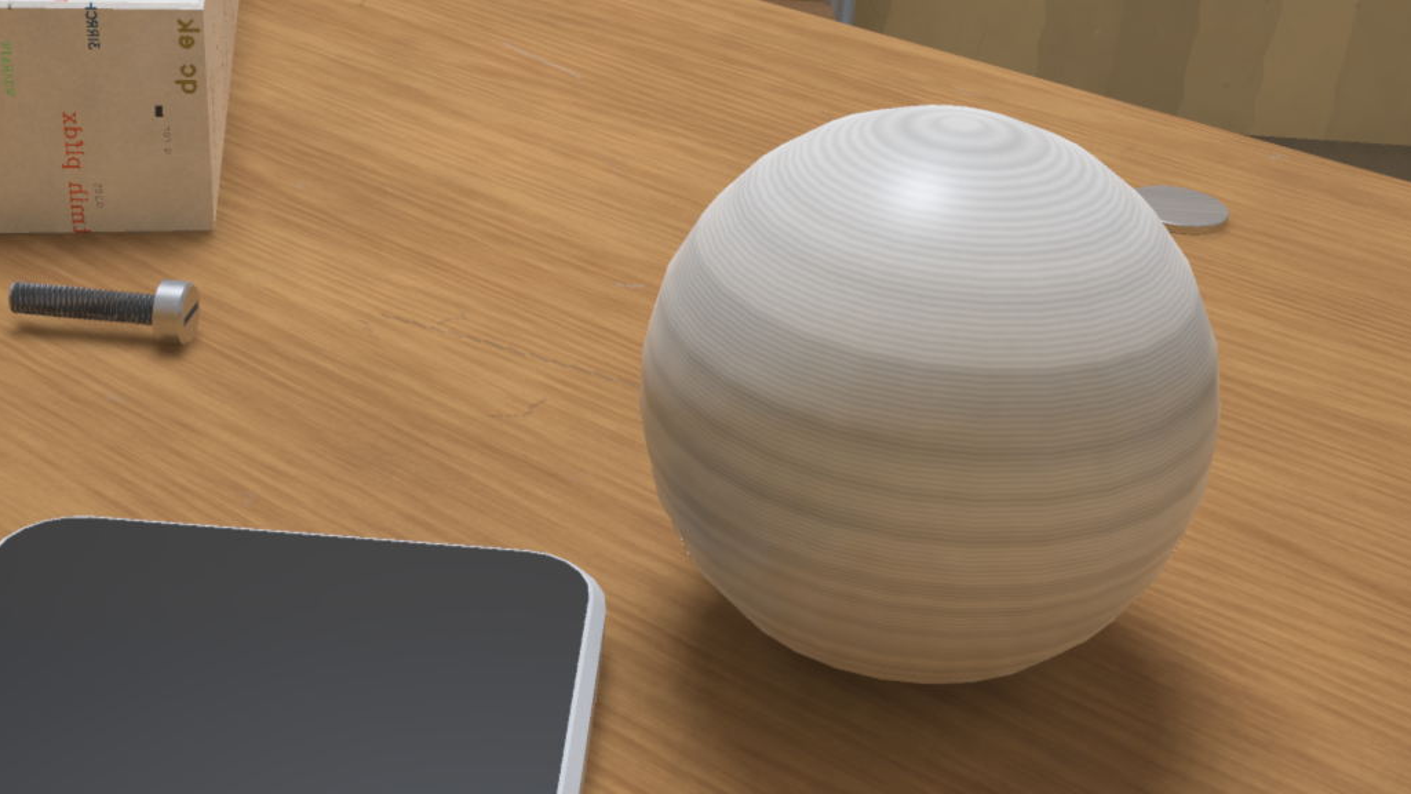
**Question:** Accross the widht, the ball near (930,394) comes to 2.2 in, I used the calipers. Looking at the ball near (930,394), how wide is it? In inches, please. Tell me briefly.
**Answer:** 2.2 in wide.

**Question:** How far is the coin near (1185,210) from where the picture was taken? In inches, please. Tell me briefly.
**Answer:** 12.4 in from the camera.

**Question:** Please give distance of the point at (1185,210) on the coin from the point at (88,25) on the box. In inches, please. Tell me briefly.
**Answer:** I get 7.1 in.

